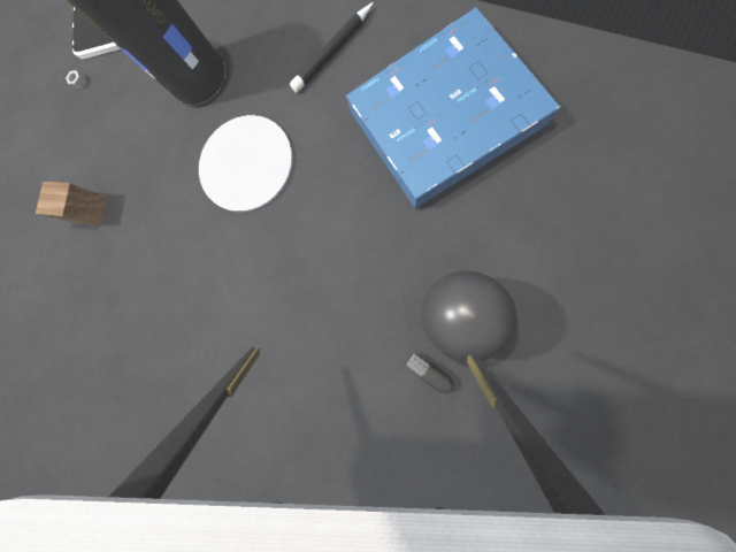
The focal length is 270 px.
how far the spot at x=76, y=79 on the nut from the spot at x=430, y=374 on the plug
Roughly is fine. about 0.51 m
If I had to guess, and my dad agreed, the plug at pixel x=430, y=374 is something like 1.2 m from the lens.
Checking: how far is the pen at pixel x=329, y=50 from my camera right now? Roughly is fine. about 0.27 m
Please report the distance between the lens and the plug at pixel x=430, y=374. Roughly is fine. about 0.22 m
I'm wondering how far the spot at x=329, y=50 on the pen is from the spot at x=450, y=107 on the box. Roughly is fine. about 0.14 m
